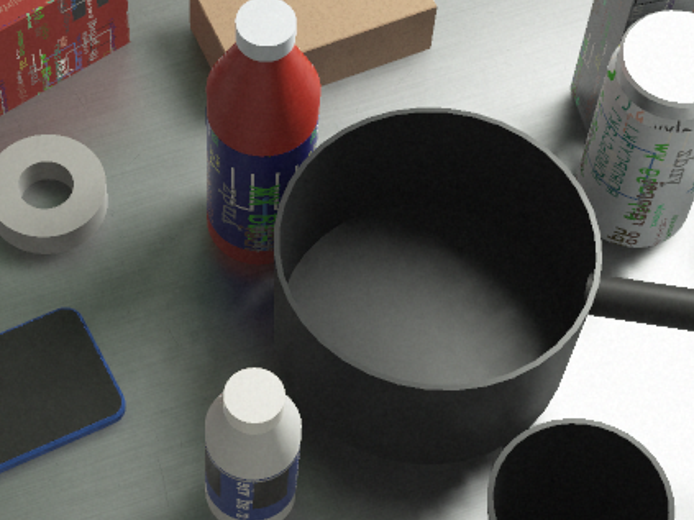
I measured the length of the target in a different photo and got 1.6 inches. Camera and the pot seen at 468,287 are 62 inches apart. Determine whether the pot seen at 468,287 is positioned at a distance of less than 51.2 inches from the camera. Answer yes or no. no
